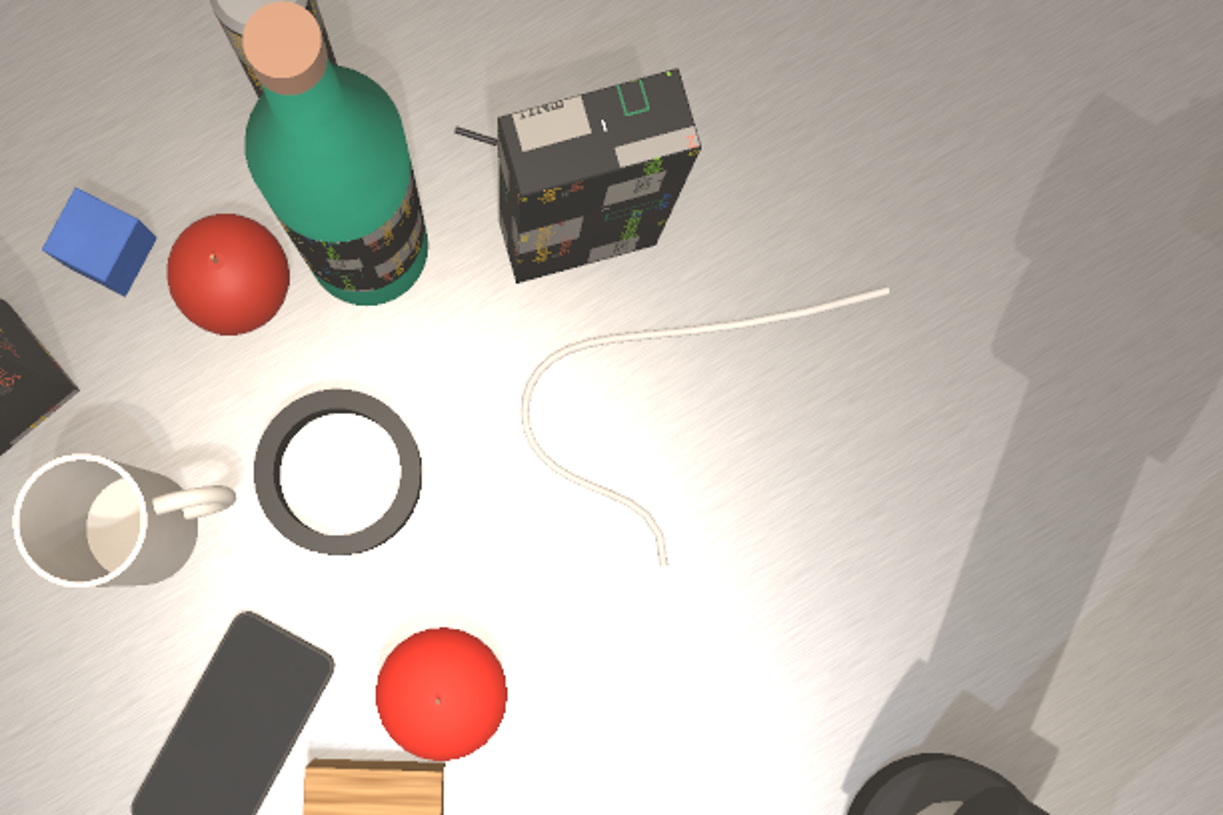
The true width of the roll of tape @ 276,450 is 10 centimeters.
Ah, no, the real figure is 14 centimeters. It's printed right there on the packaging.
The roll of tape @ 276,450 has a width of 14 centimeters.
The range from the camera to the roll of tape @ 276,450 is 105 centimeters.
